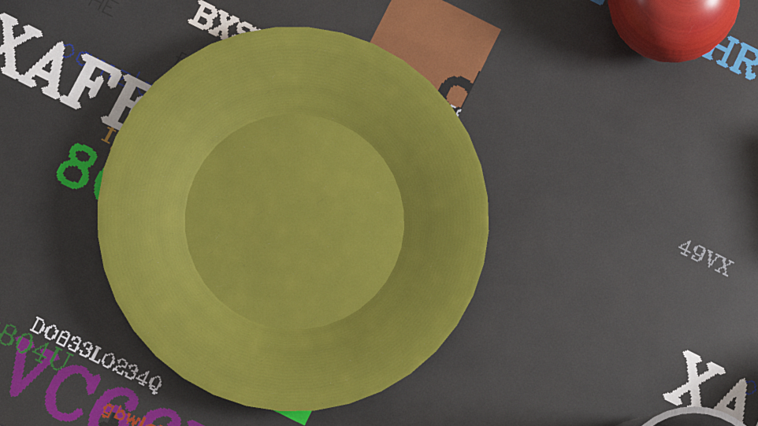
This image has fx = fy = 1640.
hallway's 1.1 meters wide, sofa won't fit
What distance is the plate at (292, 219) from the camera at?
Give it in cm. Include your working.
True size ≈ 19.7 cm
Edge pixels: (98, 219), (488, 219)
Size in pixels = 488 - 98 = 390 px
Depth = focal length × true size / size in pixels = 1640 × 19.7 / 390 = 82.8 cm
